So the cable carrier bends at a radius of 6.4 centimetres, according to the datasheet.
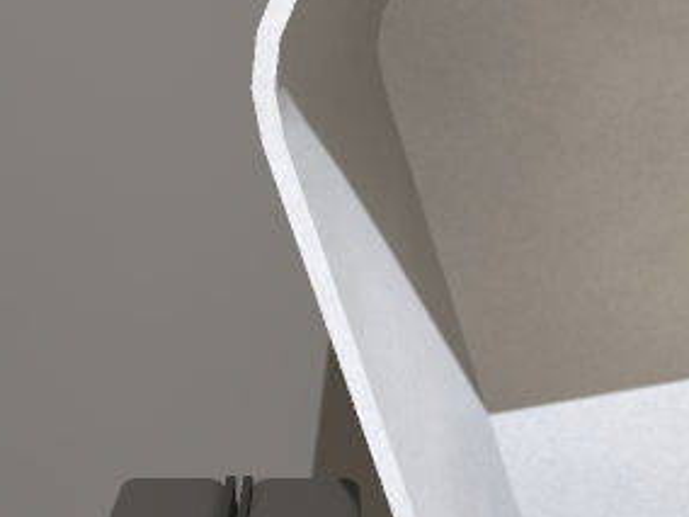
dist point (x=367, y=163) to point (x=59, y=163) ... 5.7 centimetres
